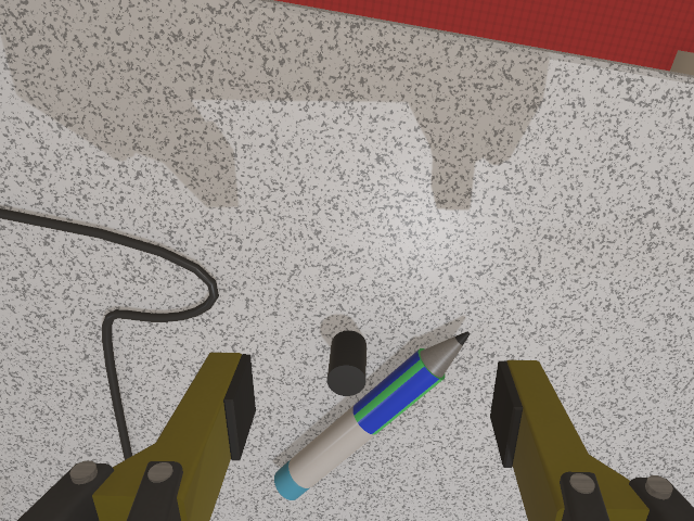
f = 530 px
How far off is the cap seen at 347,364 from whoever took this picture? 21.2 cm
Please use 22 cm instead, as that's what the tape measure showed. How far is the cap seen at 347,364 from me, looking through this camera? 22 cm
